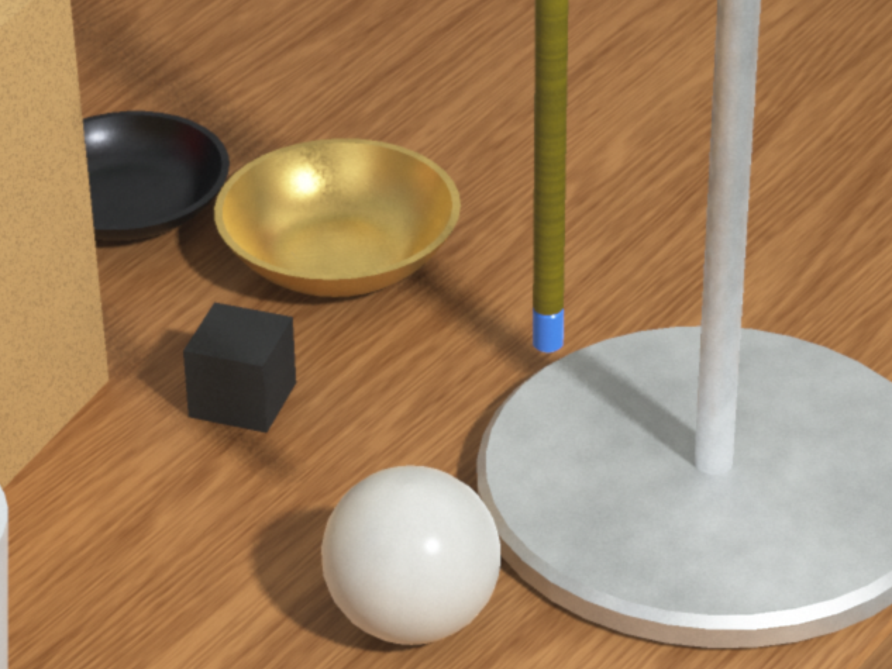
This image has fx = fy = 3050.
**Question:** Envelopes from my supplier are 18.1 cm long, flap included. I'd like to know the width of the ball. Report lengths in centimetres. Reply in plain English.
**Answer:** Around 5.5 cm, I'd say.

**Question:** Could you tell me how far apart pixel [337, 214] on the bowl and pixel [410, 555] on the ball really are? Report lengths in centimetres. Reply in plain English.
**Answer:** roughly 25 cm

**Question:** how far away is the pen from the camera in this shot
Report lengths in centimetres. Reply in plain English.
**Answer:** Roughly 83.9 cm from the viewpoint.

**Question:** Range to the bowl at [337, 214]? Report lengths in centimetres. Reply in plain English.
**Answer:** Estimated at 116.3 cm.

